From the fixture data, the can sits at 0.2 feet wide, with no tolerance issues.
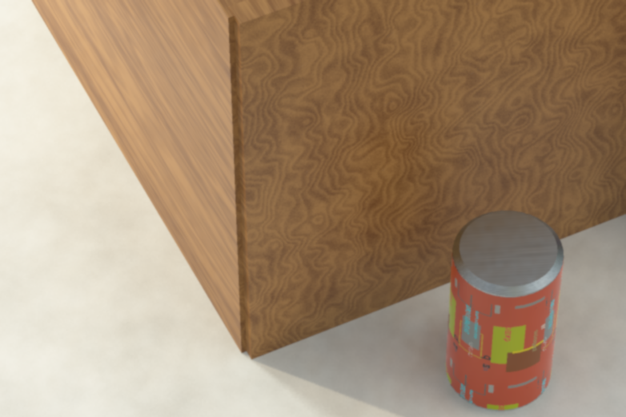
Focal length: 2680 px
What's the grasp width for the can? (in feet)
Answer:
0.2 feet
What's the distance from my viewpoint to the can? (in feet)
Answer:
4.9 feet
